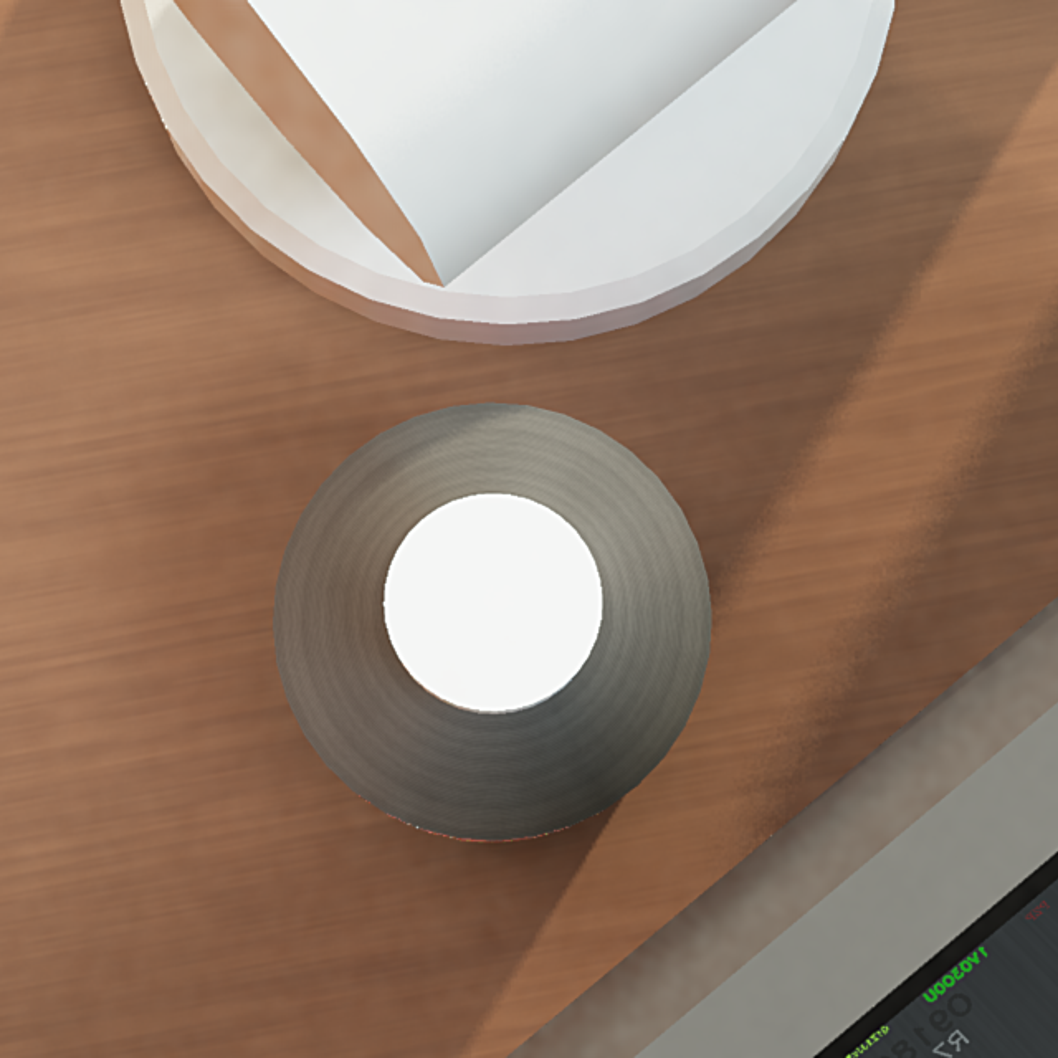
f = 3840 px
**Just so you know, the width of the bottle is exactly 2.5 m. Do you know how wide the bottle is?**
I think there's been a mix-up: it looks like 2.5 in, not 2.5 m.

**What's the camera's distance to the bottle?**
20.9 in.

